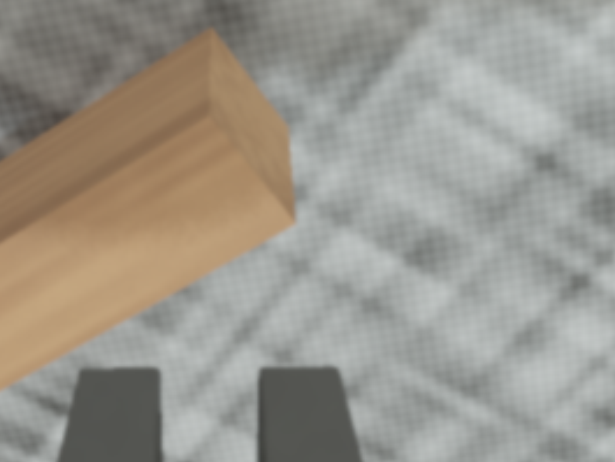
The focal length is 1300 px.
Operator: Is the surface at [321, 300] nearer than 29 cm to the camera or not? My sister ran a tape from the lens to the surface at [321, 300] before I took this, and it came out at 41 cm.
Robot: no
